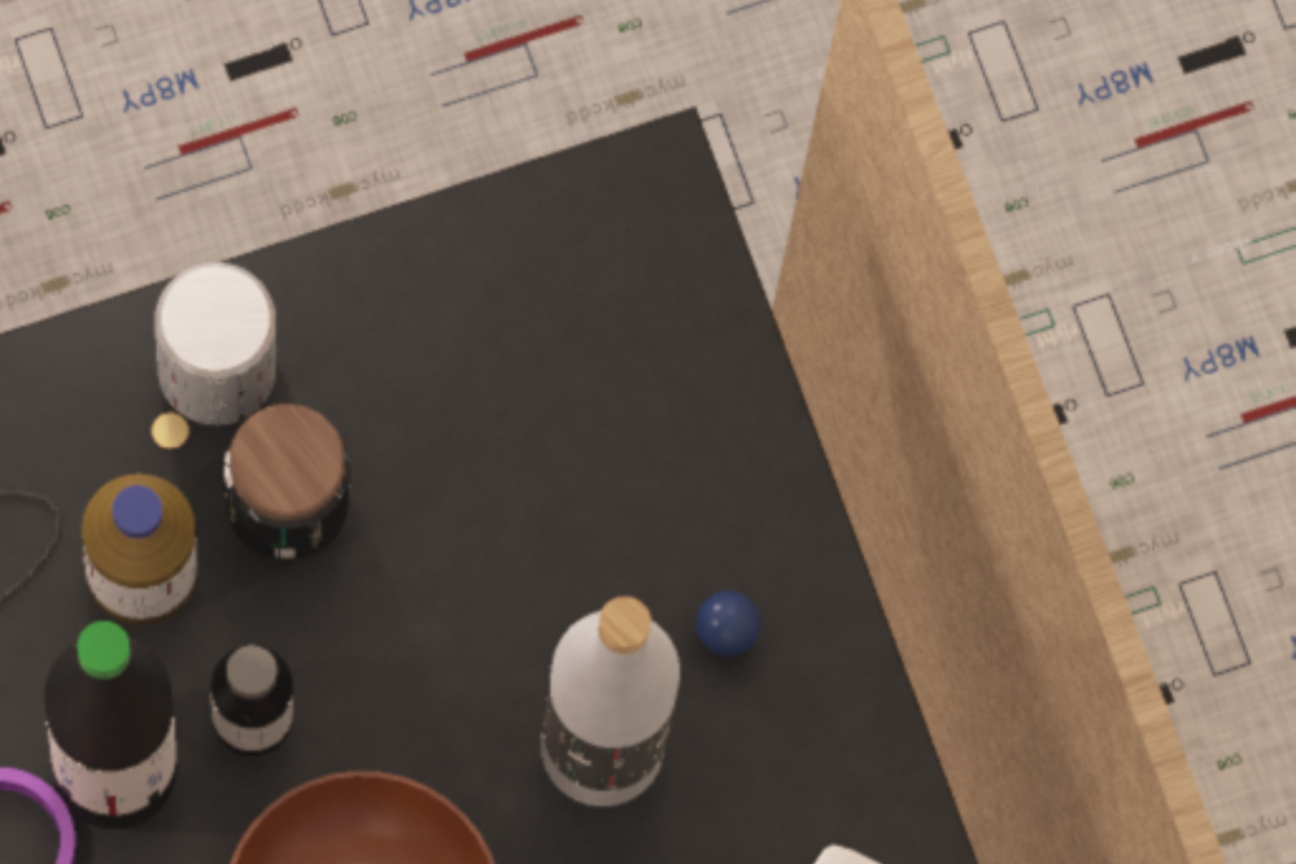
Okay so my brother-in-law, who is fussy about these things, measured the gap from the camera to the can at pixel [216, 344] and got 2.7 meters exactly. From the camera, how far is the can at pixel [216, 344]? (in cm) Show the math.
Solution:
Depth ≈ 270.0 cm (given)
There's nothing to calculate: the depth is 270.0 cm.
